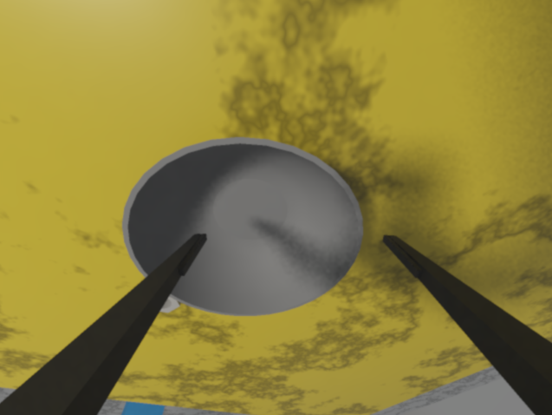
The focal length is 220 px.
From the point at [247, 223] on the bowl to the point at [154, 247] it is 7 cm.
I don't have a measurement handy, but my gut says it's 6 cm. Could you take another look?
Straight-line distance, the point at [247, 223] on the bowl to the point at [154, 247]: 7 cm.
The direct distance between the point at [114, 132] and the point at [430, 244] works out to 29 cm.
